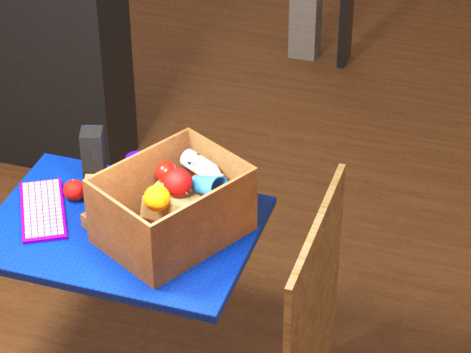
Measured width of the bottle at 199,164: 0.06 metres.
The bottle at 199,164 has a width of 0.06 metres.
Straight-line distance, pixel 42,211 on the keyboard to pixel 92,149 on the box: 0.27 metres.
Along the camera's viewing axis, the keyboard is 3.59 metres out.
